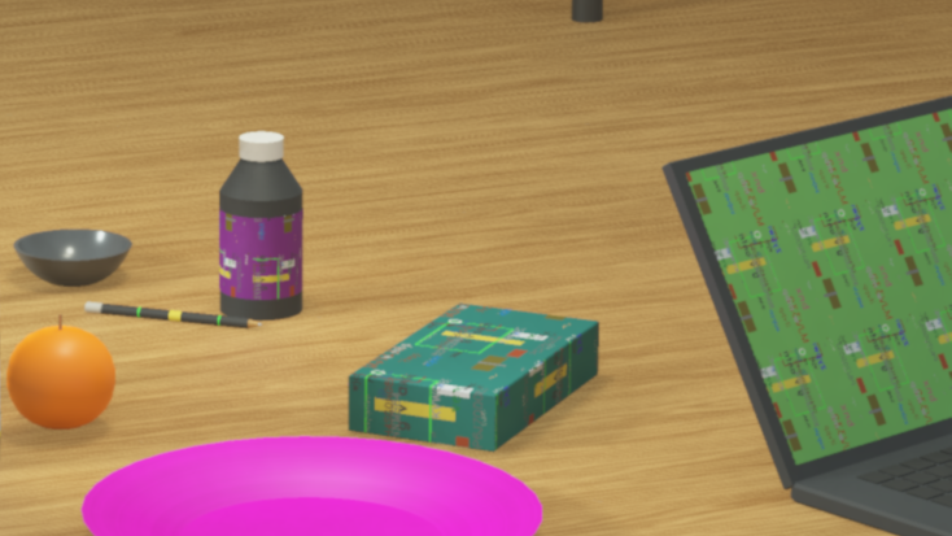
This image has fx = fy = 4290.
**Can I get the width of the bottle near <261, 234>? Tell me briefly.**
0.06 meters or so.

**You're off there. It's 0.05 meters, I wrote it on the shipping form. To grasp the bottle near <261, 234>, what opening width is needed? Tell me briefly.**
0.05 meters, going by the figure you gave.

